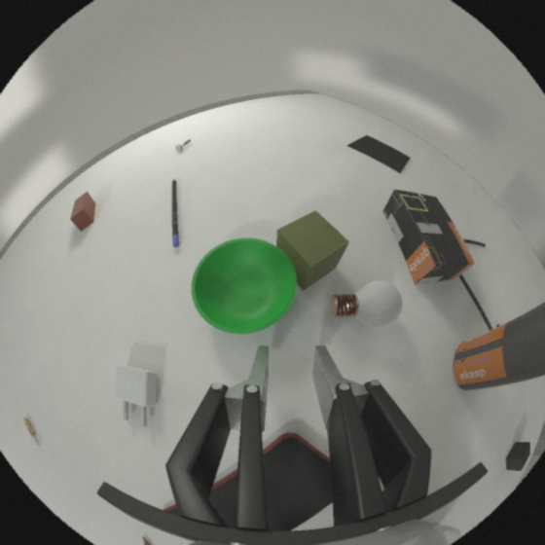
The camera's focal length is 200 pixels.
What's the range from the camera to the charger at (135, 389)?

~108 mm

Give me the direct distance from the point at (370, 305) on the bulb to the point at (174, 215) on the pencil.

~209 mm

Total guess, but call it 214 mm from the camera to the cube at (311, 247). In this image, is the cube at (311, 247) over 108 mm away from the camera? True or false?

True

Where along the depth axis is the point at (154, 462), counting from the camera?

~89 mm

